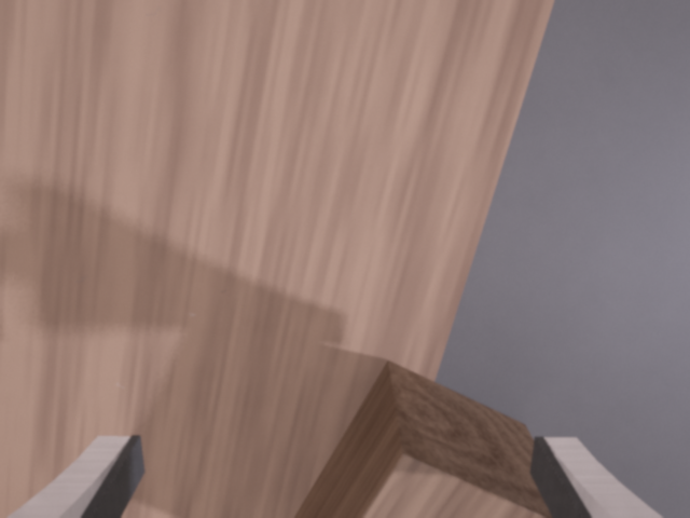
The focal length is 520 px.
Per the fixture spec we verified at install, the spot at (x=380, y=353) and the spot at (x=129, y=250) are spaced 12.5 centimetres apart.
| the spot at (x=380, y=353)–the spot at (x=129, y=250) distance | 12.5 centimetres |
